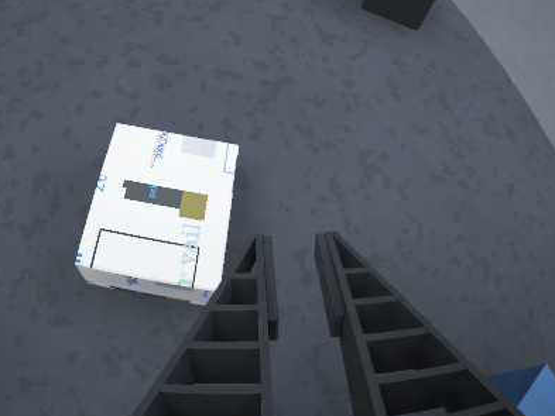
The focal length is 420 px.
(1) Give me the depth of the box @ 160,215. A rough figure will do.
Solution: I'd estimate 15 cm.
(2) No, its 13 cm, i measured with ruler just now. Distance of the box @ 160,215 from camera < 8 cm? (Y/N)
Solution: N
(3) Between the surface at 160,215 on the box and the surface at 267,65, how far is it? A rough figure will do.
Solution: It comes to 11 cm.
